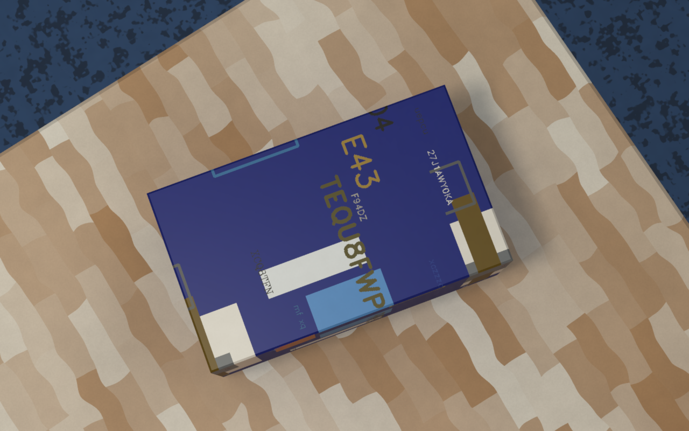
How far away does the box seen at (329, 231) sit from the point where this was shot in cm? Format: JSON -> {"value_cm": 56.8}
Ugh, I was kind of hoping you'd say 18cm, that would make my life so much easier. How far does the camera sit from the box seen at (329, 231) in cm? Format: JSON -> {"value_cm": 56.8}
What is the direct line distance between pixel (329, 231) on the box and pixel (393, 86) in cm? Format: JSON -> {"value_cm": 10}
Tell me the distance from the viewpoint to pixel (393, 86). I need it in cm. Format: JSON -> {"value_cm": 64}
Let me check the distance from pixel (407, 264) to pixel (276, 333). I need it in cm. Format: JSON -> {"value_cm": 5.8}
